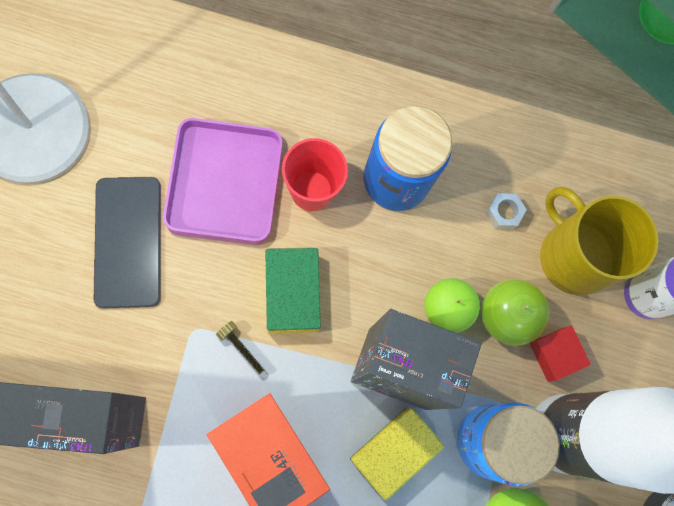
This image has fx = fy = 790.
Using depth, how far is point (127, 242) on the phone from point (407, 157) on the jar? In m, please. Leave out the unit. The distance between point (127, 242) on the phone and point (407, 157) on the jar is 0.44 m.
0.44

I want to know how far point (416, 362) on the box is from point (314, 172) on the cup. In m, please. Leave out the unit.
0.4

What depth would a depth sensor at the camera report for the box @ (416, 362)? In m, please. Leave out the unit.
0.94

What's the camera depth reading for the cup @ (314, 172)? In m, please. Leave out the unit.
1.22

